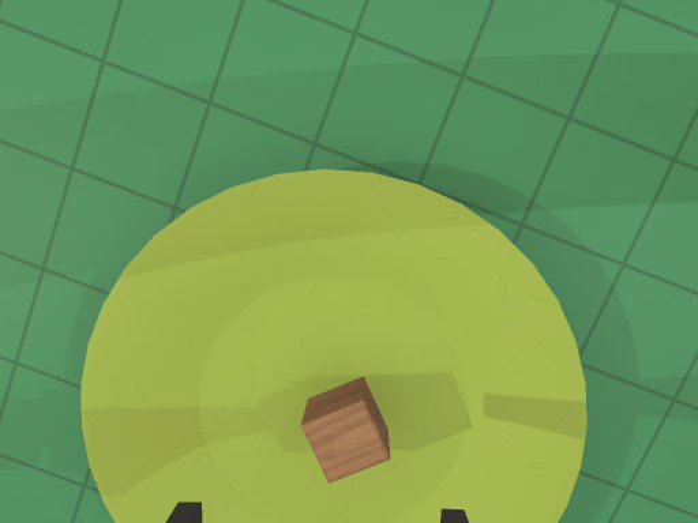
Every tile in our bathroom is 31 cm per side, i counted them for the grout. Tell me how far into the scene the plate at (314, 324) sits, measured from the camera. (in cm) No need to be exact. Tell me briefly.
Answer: The depth is 22 cm.
